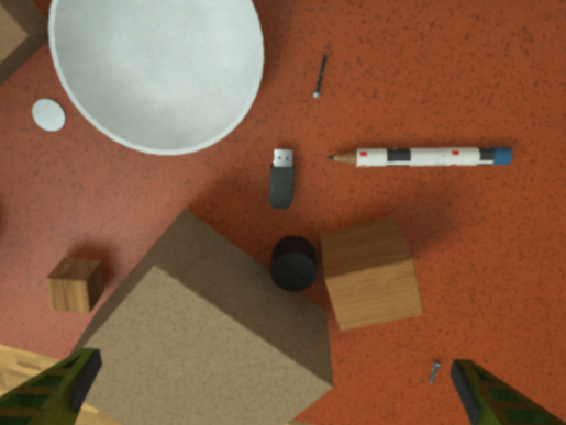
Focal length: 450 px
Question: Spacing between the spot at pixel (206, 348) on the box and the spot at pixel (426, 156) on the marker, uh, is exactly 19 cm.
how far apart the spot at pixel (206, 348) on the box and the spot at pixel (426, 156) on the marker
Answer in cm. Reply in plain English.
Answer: The vector from the spot at pixel (206, 348) on the box to the spot at pixel (426, 156) on the marker has a length of 19 cm.

